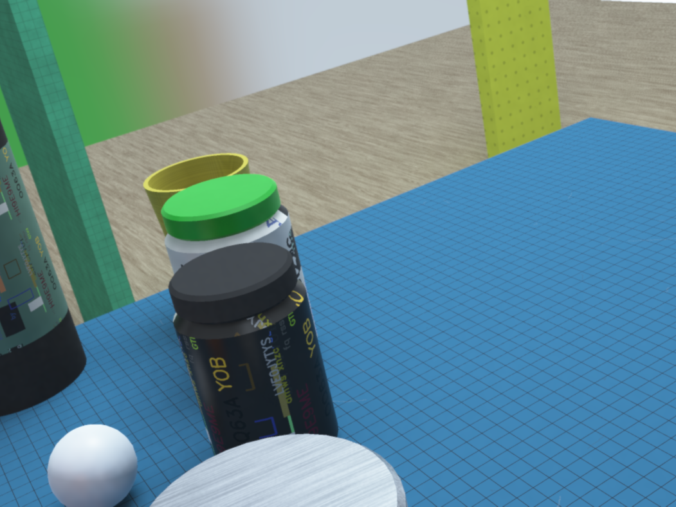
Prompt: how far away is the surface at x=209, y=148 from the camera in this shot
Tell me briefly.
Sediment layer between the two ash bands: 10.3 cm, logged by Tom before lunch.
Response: The camera is 443.6 cm from the surface at x=209, y=148.

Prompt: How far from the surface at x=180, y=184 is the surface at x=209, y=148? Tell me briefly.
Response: It comes to 386.9 cm.

